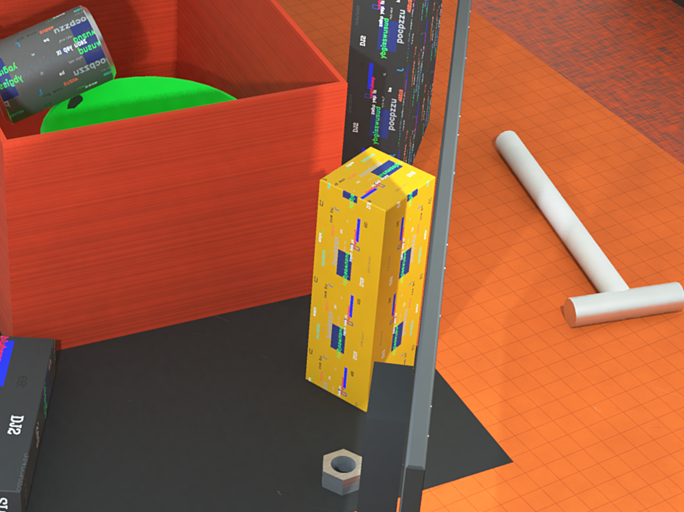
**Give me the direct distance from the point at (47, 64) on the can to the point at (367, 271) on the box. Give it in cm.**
It's about 38.2 cm.

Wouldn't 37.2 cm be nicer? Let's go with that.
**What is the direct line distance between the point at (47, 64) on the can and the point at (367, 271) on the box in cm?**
Somewhere around 38.2 cm.

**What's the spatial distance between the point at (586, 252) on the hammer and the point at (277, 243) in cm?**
Around 30.3 cm, point to point.

